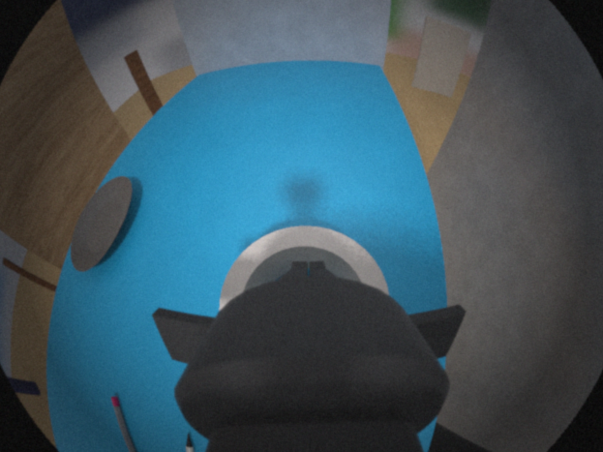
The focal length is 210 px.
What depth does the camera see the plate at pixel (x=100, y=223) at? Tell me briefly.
About 8.6 inches from the camera.
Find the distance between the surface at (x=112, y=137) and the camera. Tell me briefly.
Approximately 29.3 inches.
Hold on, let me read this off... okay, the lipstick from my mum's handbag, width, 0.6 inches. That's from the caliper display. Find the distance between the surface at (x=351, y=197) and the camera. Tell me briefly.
Maybe 8.2 inches.
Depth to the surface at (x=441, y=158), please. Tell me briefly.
It's about 25 inches away.
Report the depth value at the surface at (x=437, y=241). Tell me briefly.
Estimated at 7 inches.
